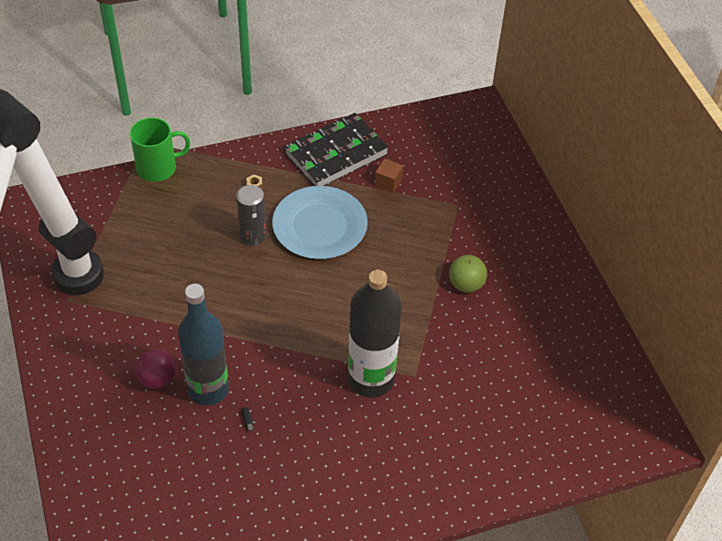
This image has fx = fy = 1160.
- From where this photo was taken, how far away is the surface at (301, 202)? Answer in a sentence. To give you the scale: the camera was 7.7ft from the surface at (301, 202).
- It's 7.7ft.
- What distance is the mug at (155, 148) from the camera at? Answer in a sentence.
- That's 7.6ft.
